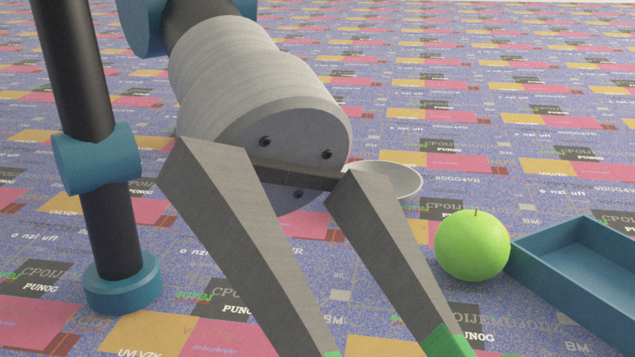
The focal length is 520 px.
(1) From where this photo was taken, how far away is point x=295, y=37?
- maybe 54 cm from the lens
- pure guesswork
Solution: The camera sees point x=295, y=37 at a depth of 185 cm.
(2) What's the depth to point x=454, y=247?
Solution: The camera sees point x=454, y=247 at a depth of 56 cm.
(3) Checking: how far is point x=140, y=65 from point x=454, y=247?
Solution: Taking depth into account, point x=140, y=65 and point x=454, y=247 are 123 cm apart.
